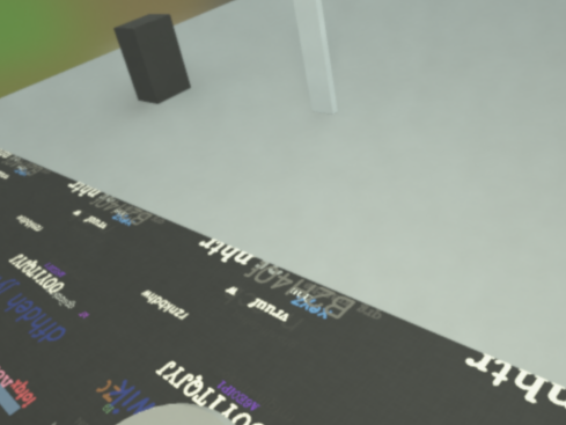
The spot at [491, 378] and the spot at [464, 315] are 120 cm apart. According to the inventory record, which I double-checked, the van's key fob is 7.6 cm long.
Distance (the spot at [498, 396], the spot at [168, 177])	232.5 cm
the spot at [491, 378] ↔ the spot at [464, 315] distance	120 cm
